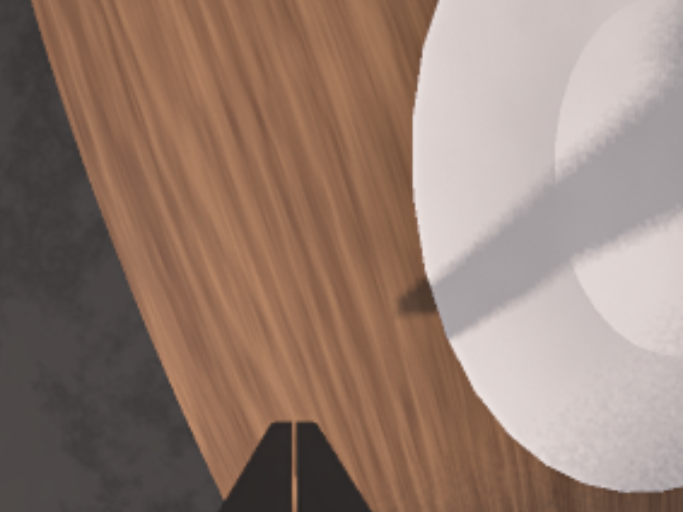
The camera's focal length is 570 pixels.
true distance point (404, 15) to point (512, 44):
0.03 m
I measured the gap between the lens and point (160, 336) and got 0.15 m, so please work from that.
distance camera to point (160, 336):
0.15 m
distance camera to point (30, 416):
0.15 m
